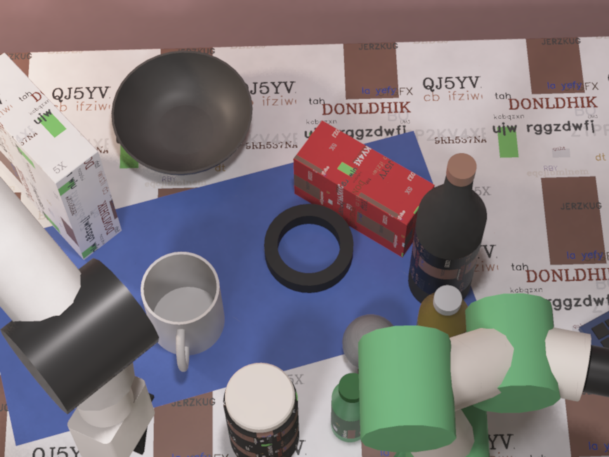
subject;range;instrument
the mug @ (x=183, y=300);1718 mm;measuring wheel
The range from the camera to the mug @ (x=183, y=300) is 1718 mm.
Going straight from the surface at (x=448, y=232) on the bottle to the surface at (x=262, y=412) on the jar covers 276 mm.
